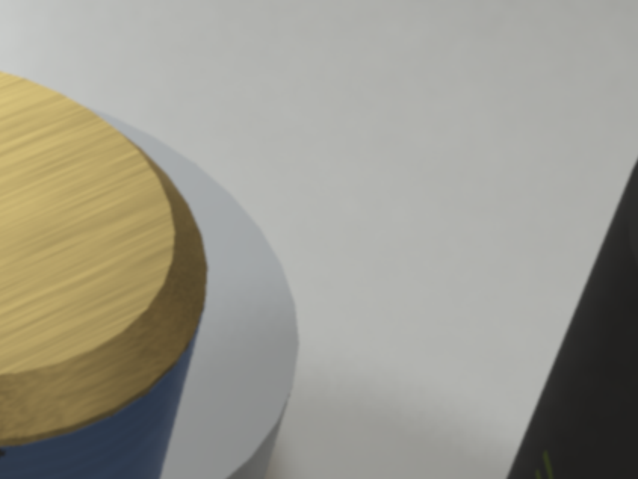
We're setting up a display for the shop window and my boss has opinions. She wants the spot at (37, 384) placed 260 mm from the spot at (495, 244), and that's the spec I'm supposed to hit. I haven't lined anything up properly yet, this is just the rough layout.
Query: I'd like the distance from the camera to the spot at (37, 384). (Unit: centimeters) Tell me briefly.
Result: Roughly 19.7 cm from the viewpoint.
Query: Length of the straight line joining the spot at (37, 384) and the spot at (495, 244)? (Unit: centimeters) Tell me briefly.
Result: The distance is about 25 cm.
